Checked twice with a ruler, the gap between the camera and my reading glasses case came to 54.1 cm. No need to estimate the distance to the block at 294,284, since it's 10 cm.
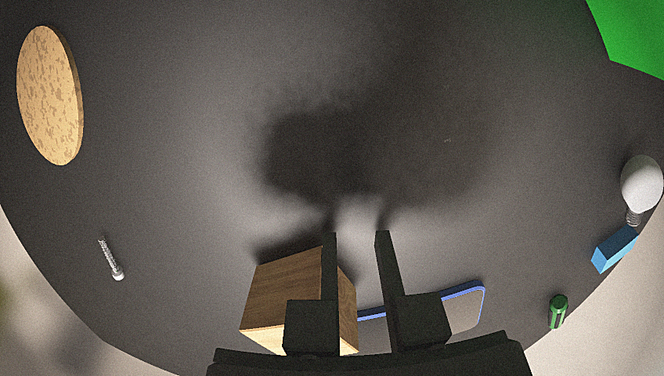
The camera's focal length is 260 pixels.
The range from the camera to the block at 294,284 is 10 cm.
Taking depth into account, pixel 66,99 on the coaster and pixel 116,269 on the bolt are 12.2 cm apart.
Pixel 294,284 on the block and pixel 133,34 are 11.9 cm apart.
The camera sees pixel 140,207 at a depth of 10.5 cm.
